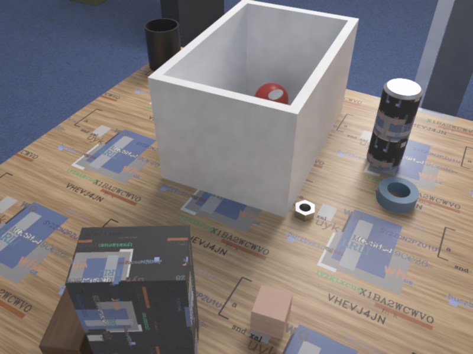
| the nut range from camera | 63.5 centimeters. |
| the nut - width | 2.6 centimeters. |
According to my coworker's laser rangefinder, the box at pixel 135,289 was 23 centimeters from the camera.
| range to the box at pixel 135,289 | 23 centimeters. |
